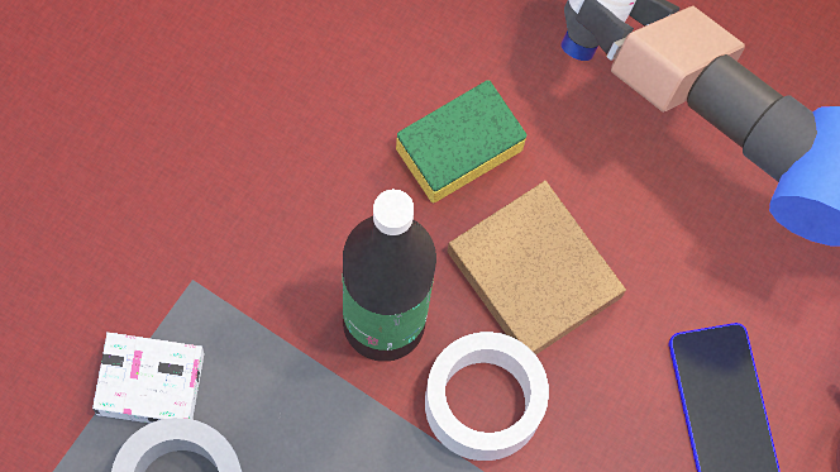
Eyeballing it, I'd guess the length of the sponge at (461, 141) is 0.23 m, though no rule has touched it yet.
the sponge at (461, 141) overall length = 0.11 m
